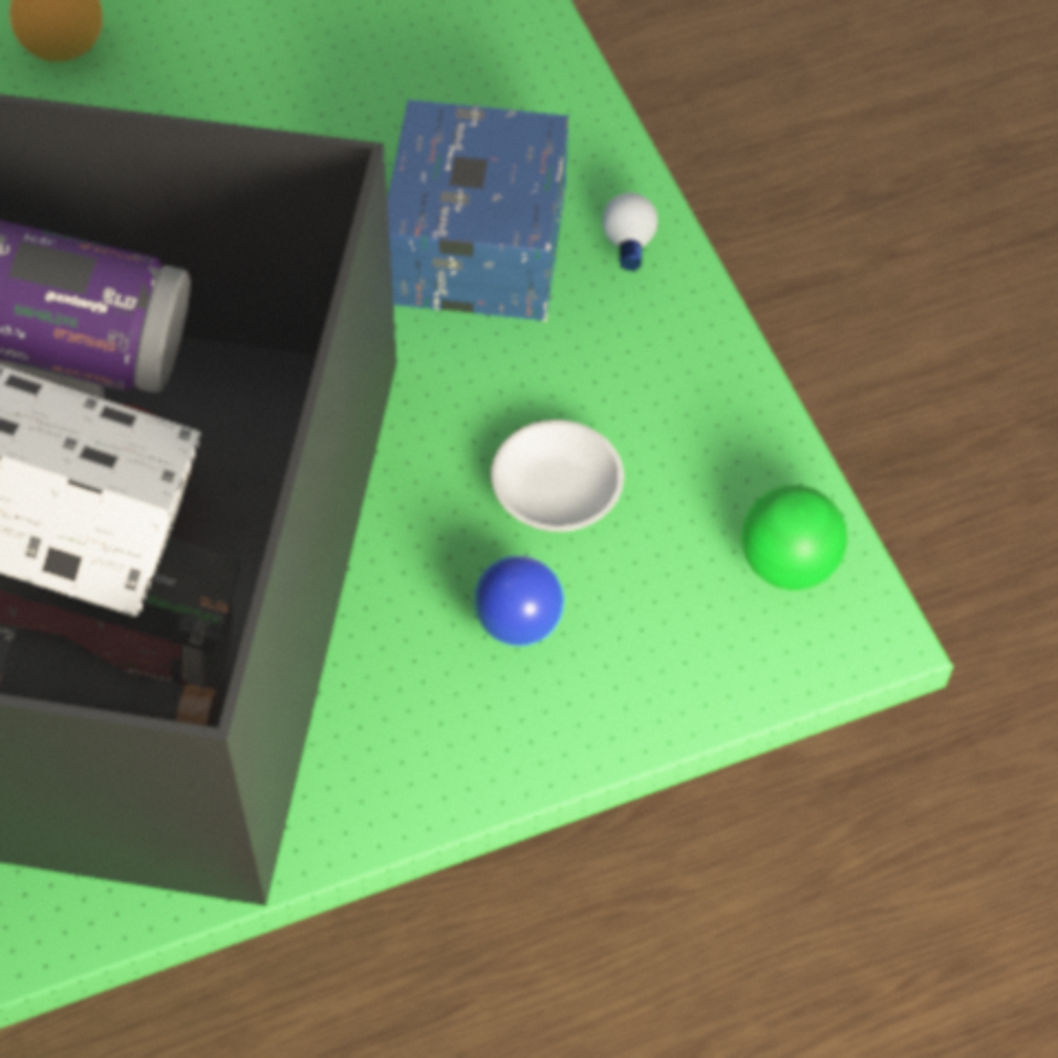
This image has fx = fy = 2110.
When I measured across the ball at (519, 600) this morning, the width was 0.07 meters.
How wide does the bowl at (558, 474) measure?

0.11 meters

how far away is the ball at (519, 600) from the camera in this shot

1.66 meters

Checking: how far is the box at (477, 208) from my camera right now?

1.83 meters

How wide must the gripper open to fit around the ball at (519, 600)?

0.07 meters

